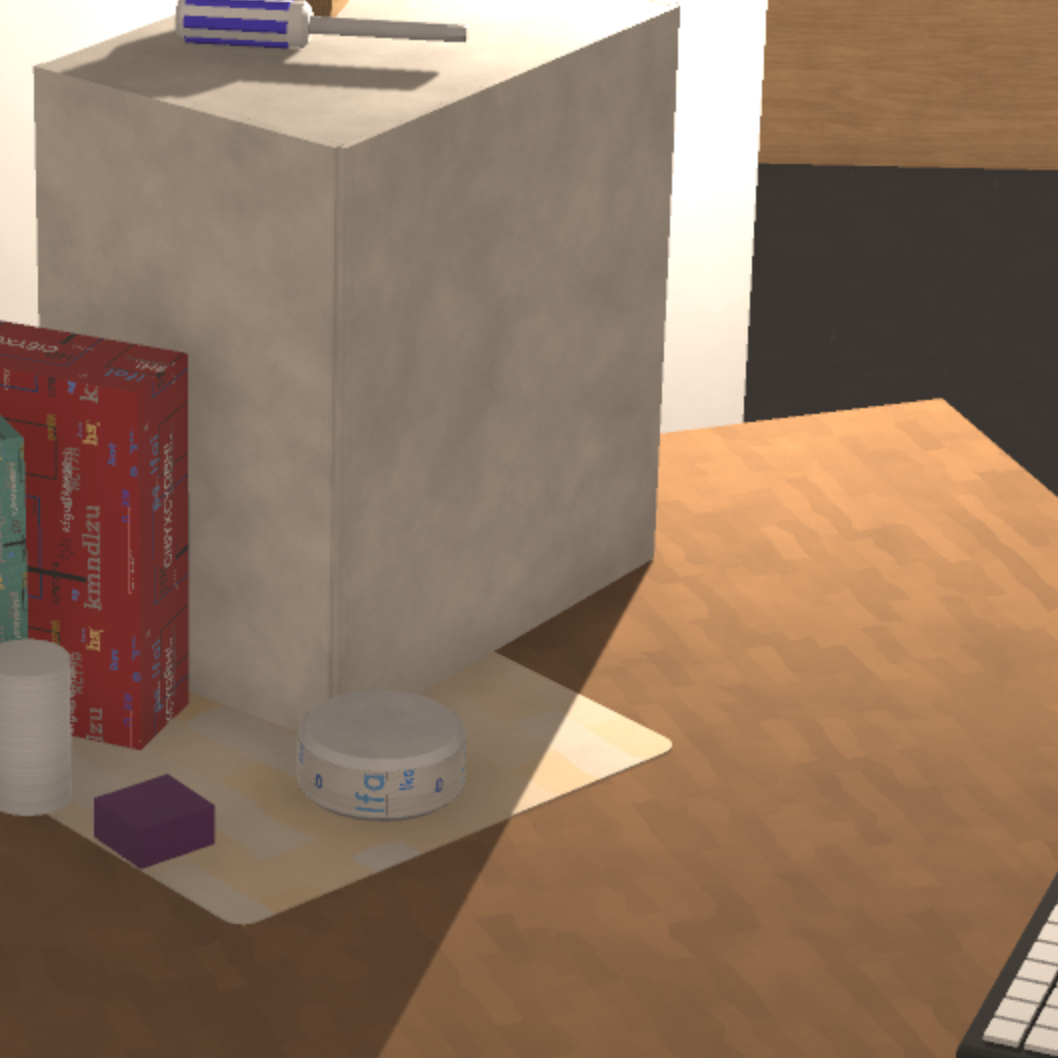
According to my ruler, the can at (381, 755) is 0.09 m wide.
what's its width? 0.09 m
